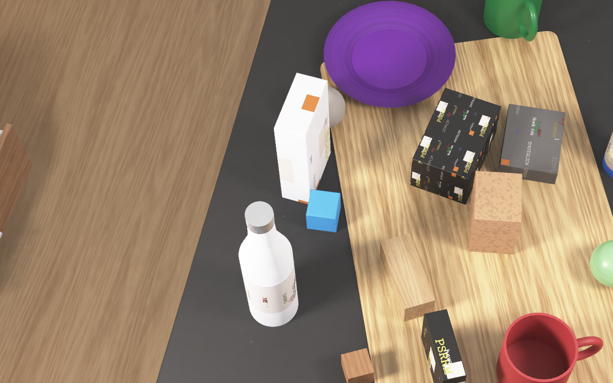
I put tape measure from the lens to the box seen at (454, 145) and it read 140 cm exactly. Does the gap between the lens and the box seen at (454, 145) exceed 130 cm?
yes
